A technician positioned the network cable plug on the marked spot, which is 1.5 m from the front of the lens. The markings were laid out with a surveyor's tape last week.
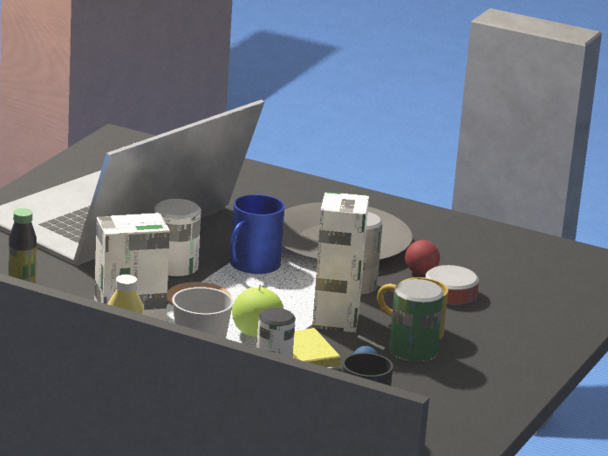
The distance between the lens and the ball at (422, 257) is 3.8 m.
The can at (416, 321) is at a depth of 3.52 m.
